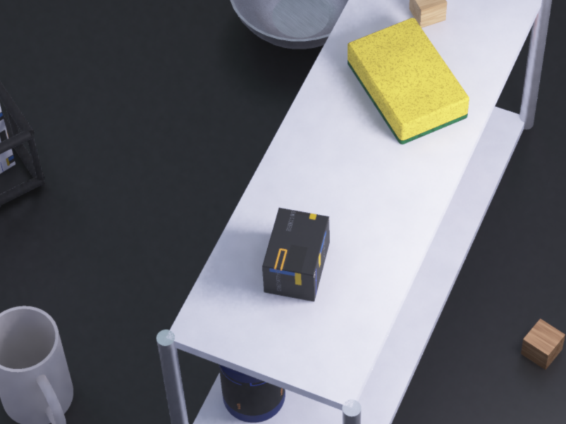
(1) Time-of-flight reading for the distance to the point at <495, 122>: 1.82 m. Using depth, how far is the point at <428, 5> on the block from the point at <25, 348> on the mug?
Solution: The distance from the point at <428, 5> on the block to the point at <25, 348> on the mug is 0.49 m.
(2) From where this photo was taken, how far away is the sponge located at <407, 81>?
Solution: The sponge located at <407, 81> is at a depth of 1.57 m.
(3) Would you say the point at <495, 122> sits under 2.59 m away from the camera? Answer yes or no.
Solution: yes
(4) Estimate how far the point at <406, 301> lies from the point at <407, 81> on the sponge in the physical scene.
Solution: Between the point at <407, 81> on the sponge and the point at <406, 301>, the distance is 0.24 m.
